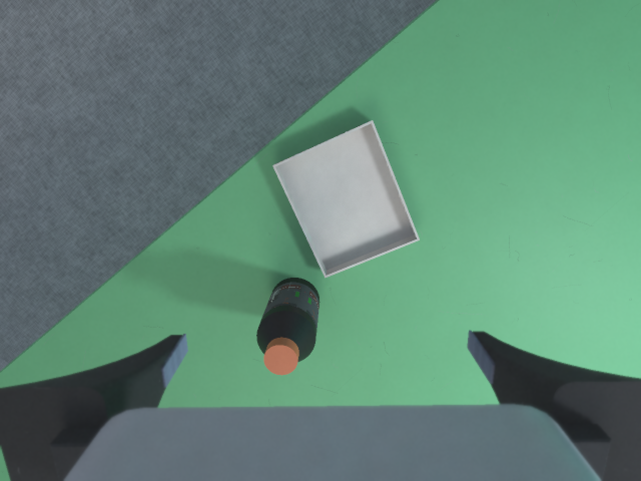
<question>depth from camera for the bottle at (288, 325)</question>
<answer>About 376 millimetres</answer>
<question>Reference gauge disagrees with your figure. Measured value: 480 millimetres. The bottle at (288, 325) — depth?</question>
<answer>480 millimetres</answer>
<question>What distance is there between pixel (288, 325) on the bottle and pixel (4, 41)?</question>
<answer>About 1593 millimetres</answer>
